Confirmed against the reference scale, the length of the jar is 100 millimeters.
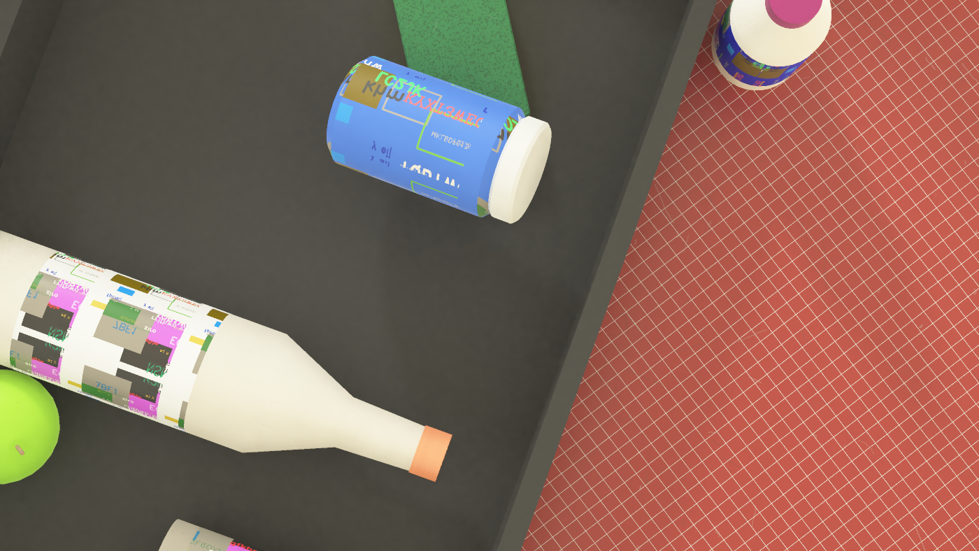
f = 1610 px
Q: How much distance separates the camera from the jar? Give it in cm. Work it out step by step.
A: Real size ≈ 10.0 cm (from the question)
Opposite edges: (333, 102), (540, 177)
Size in pixels = √((540 − 333)² + (177 − 102)²) = 220 px
Depth = focal length × real size / size in pixels = 1610 × 10.0 / 220 = 73.2 cm
